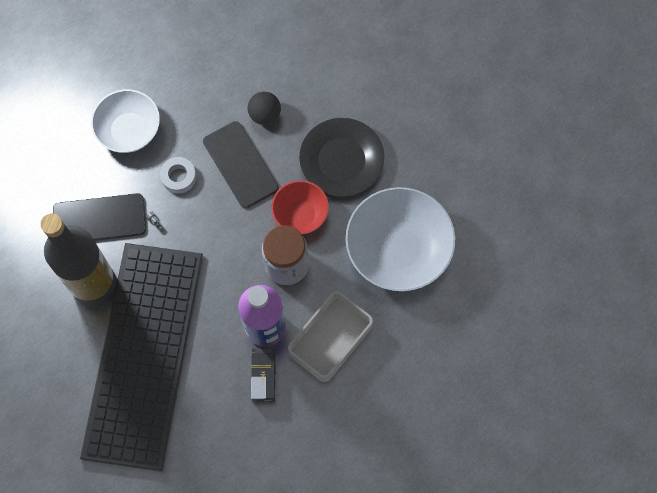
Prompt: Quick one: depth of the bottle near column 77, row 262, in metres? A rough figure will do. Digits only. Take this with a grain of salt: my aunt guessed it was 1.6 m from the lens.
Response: 1.7

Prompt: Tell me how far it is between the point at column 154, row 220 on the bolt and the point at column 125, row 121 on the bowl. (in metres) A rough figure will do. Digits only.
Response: 0.2

